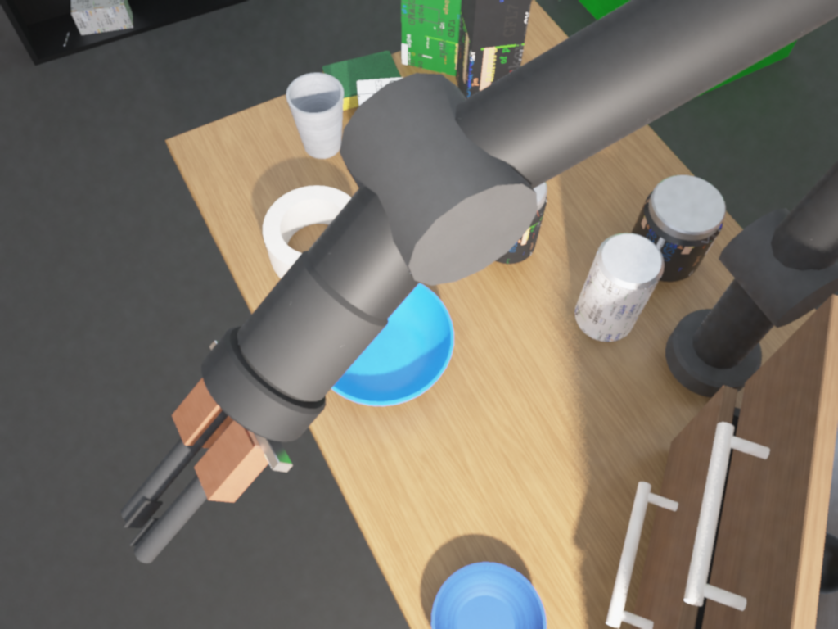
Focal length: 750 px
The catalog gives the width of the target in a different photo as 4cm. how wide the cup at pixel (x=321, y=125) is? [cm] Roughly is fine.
6cm
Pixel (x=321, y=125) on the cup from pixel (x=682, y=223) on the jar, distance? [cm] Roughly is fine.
42cm
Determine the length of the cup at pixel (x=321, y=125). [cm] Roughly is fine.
10cm
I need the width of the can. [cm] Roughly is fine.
6cm
